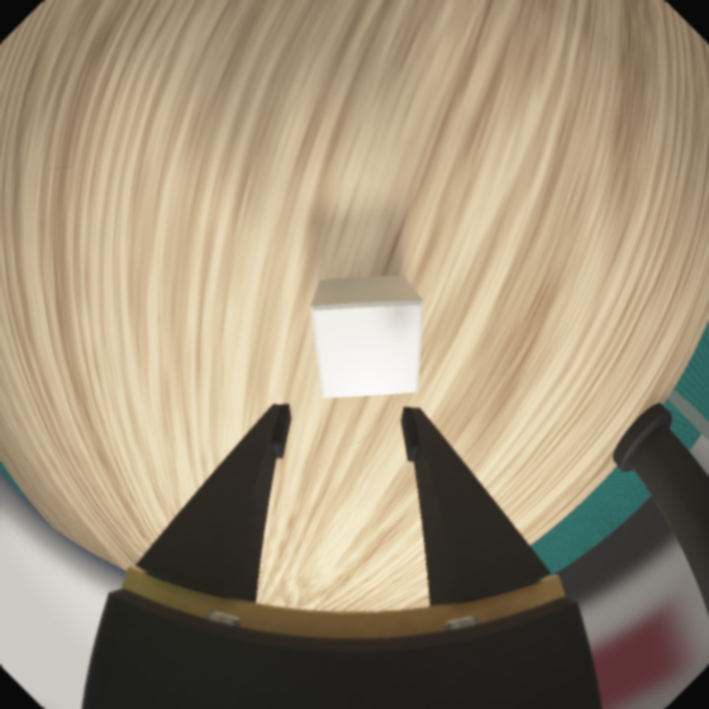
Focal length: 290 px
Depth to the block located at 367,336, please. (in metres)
0.105 m
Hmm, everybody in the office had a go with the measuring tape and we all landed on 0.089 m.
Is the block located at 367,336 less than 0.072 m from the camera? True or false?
false
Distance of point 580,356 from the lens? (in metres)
0.134 m
